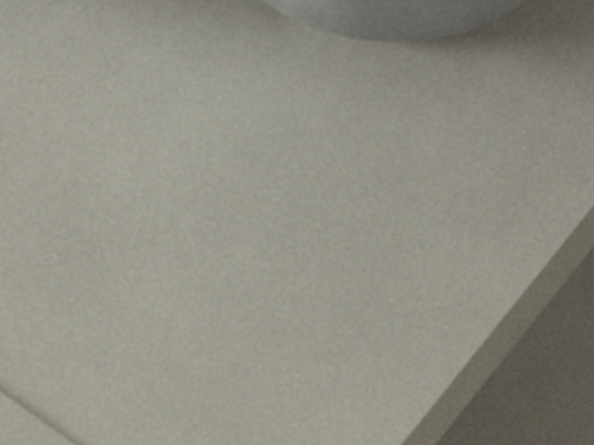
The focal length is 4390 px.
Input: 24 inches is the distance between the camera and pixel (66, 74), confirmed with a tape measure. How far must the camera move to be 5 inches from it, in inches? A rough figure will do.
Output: 19 inches
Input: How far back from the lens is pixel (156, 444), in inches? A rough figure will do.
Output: Approximately 23 inches
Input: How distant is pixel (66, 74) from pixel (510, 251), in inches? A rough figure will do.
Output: Approximately 3 inches
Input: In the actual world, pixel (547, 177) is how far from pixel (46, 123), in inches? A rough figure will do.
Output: Approximately 3 inches
